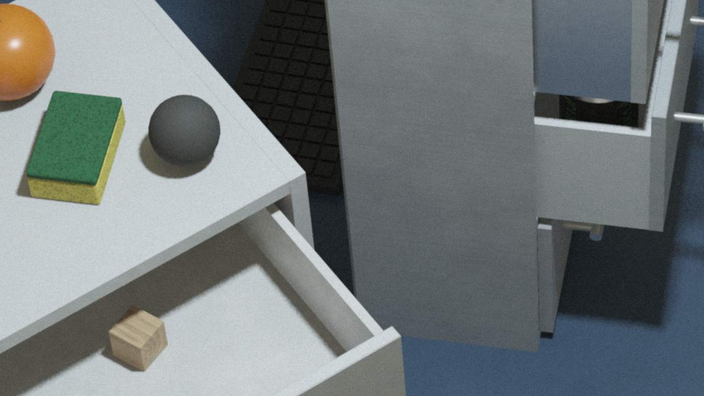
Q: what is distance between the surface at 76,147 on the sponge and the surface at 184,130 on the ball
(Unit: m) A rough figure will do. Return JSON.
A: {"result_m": 0.1}
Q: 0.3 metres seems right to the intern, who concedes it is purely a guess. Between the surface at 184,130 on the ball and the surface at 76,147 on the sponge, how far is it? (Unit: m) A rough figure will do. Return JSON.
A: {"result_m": 0.1}
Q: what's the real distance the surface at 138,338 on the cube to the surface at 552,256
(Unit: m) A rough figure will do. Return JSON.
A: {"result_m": 0.4}
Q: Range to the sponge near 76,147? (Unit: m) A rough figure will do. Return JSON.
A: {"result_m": 2.4}
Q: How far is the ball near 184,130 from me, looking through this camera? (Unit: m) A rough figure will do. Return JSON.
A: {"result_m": 2.4}
